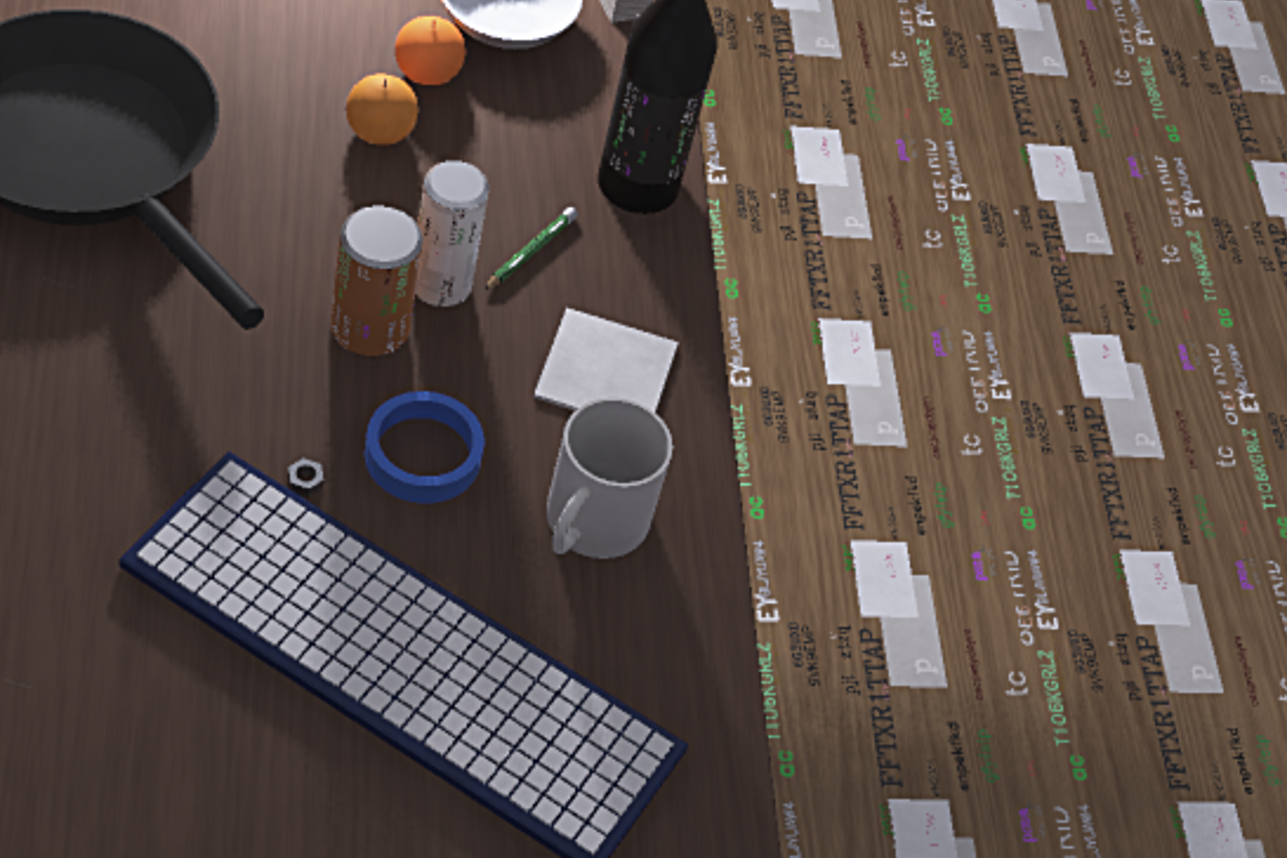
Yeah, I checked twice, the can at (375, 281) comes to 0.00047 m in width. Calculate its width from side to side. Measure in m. It looks closer to 0.06 m, so I'd double-check that 0.00047 m.
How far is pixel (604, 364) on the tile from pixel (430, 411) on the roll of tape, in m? Close to 0.16 m.
